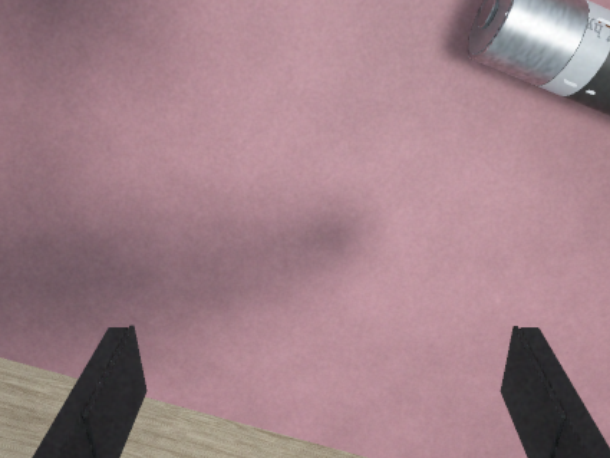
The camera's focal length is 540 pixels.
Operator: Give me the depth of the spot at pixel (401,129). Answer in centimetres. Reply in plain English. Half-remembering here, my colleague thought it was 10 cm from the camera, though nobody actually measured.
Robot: Looks like 15 cm.
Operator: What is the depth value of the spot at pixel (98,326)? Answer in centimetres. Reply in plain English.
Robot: Looks like 17 cm.
